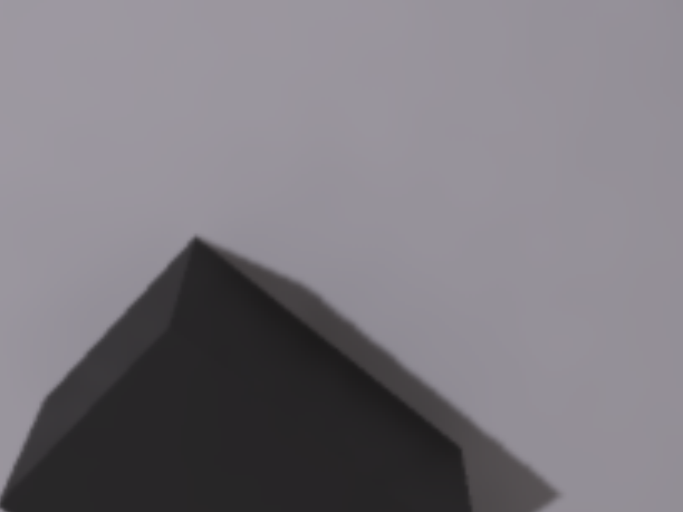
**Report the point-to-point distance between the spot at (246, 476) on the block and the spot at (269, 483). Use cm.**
0.4 centimetres

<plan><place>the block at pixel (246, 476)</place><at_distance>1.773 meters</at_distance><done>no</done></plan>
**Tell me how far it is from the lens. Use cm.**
15.6 centimetres

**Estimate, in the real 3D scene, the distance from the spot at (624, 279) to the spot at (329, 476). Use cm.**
6.1 centimetres

